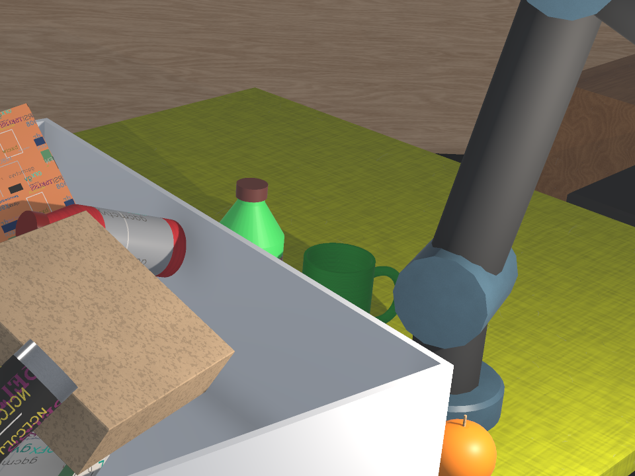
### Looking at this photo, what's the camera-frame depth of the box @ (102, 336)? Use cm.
Looks like 98.9 cm.

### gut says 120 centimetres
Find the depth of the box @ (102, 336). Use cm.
About 98.9 cm.

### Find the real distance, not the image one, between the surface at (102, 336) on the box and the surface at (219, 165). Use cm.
Somewhere around 83.2 cm.

